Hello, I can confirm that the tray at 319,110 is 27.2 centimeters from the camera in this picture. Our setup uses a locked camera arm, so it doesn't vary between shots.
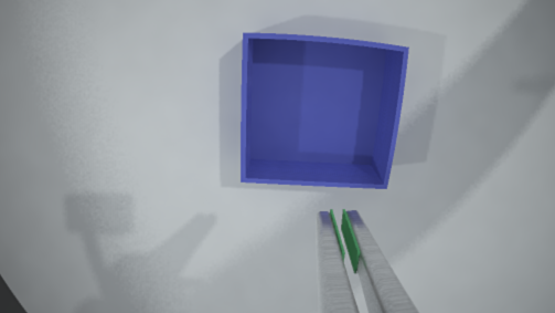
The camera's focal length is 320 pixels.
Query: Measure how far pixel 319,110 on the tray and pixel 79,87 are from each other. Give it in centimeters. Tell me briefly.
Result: Straight line: 23.4 centimeters.
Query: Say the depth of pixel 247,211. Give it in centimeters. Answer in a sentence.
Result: The camera is 31.3 centimeters from pixel 247,211.
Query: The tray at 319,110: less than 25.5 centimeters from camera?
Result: no
